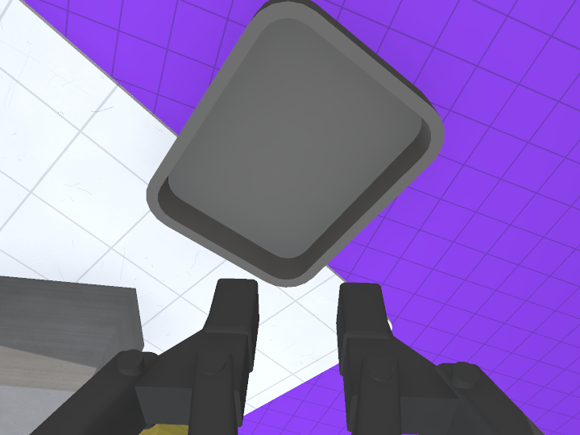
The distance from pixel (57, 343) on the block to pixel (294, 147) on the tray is 14.5 cm.
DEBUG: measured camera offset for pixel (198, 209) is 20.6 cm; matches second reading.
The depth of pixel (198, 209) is 20.6 cm.
